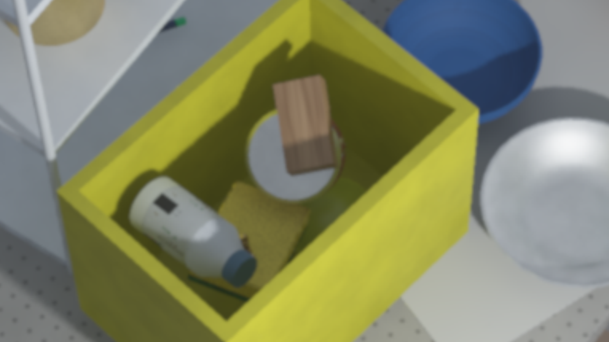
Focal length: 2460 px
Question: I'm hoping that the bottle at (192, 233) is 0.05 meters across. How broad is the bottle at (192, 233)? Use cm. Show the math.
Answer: Depth ≈ 206.3 cm
Endpoints: (178, 258), (212, 212)
Span in pixels = √((212 - 178)² + (258 - 212)²) = 57 px
True span = depth × span in pixels / focal length = 206.3 × 57 / 2460 = 4.8 cm
